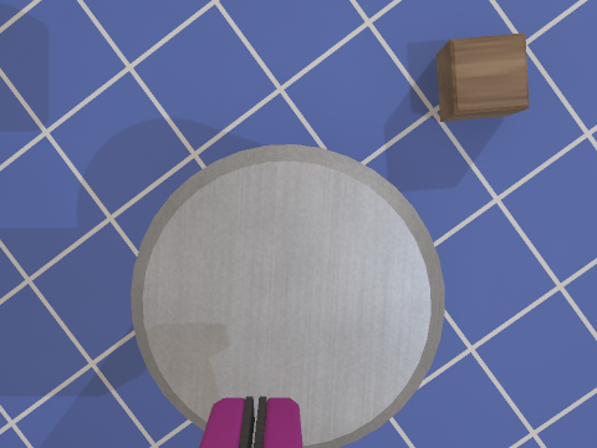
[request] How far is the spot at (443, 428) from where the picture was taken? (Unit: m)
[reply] About 0.246 m.
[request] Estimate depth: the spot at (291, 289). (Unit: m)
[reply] About 0.133 m.
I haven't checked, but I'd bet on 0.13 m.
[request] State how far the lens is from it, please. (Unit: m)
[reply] About 0.133 m.
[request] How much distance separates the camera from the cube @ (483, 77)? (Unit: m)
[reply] About 0.21 m.
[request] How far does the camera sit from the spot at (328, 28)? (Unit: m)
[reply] About 0.237 m.
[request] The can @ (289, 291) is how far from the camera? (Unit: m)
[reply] About 0.133 m.
